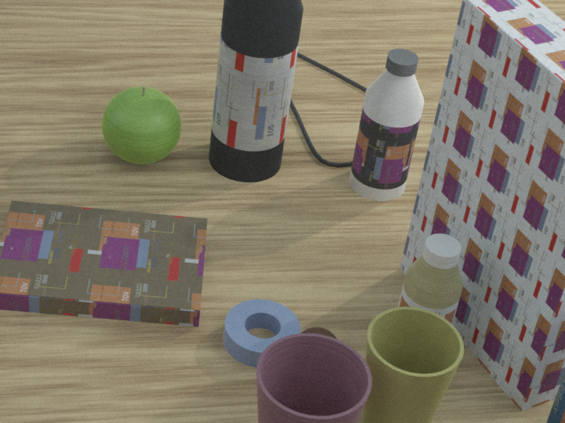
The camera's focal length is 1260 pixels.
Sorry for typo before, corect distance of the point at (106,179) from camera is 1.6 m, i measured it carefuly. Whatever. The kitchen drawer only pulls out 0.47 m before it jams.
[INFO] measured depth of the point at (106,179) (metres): 1.6
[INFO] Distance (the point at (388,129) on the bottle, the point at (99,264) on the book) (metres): 0.39
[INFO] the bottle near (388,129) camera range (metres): 1.56
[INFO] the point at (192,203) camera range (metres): 1.58
